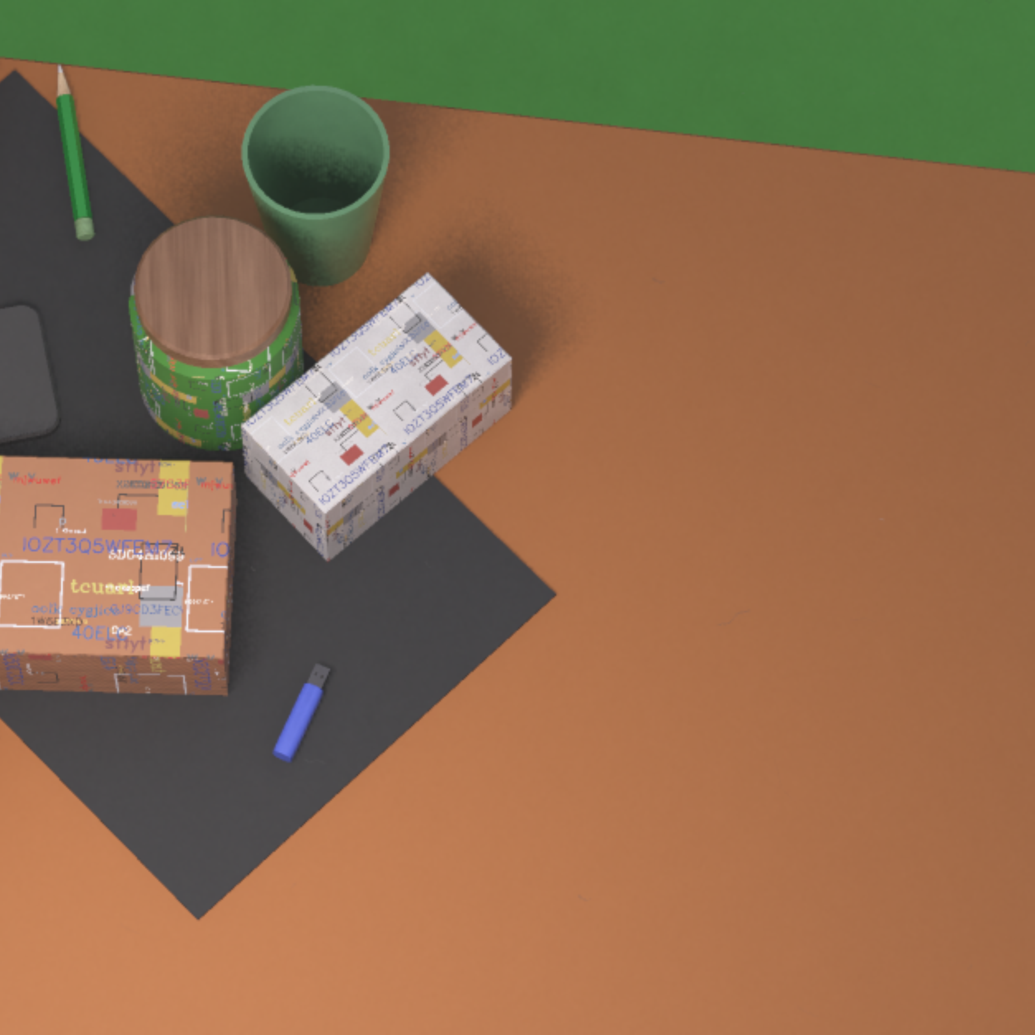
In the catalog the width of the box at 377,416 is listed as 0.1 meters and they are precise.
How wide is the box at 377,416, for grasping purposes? 0.1 meters
